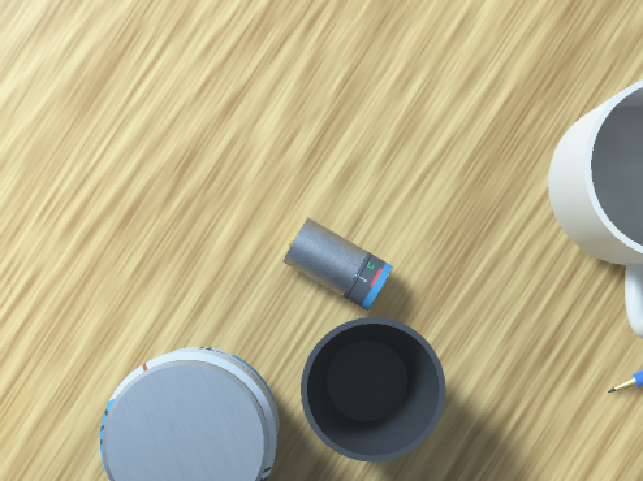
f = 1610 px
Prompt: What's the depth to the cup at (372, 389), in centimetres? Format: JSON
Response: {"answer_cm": 82.2}

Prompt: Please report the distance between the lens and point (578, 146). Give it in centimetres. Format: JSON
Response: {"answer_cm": 74.8}

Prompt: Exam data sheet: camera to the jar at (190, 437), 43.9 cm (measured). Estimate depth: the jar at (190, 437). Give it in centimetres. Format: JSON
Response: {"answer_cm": 43.9}

